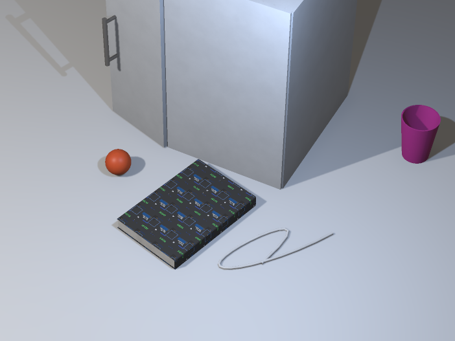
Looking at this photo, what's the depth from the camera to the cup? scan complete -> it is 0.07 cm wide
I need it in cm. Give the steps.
0.07 cm can't be right, so I'll go by the picture.
True span: about 7.4 cm
Opposite edges: (401, 134), (435, 134)
Span in the image = 435 - 401 = 34 px
Focal length: about 1270 px
Depth = focal length * true span / span in the image = 1270 * 7.4 / 34 = 276.4 cm
